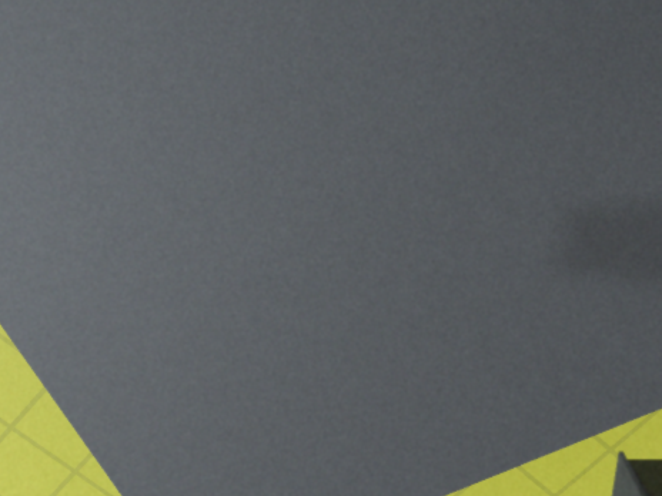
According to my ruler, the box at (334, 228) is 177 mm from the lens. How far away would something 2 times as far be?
354 mm.
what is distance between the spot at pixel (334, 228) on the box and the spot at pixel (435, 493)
84 mm.
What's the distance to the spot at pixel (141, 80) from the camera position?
167 mm.
